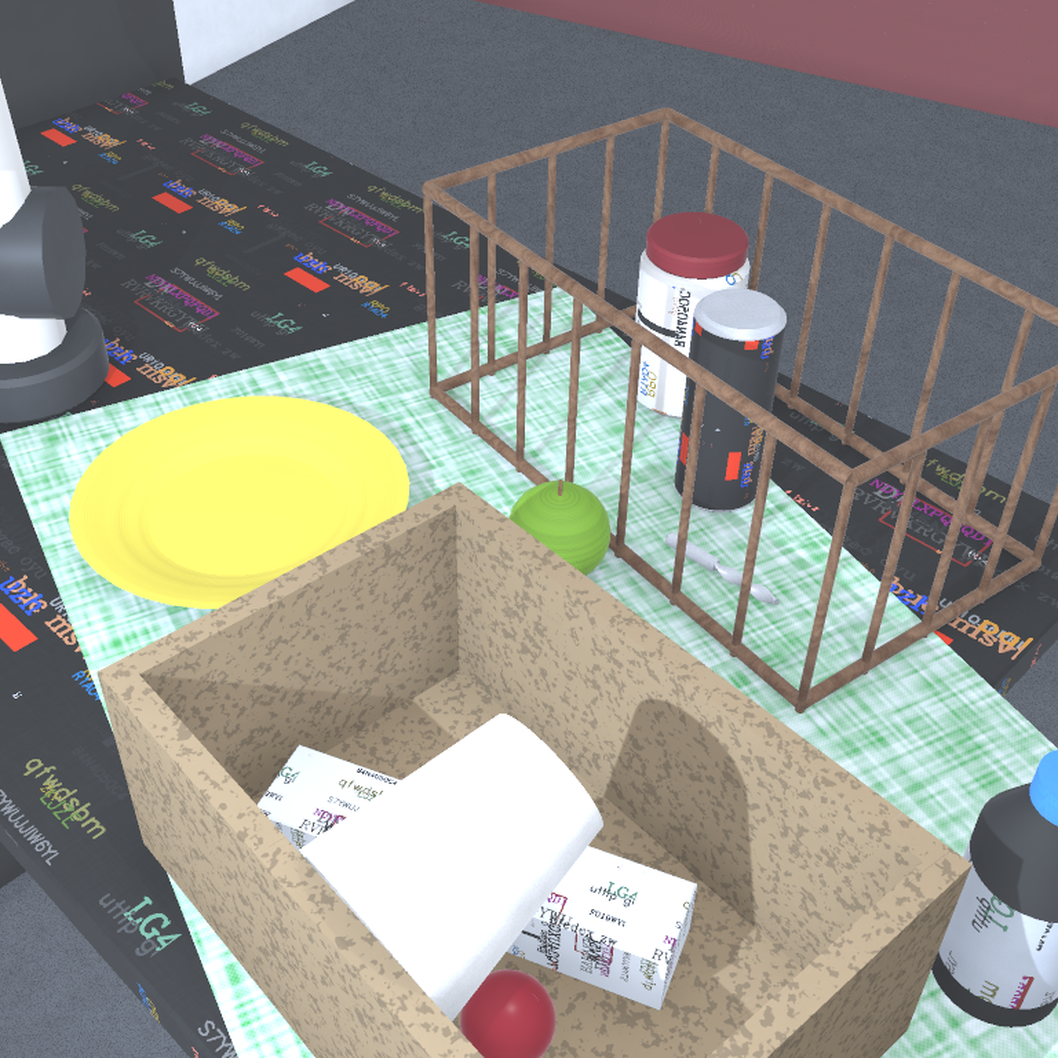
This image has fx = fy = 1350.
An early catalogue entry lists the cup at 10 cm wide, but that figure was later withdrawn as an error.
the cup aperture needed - 9 cm.
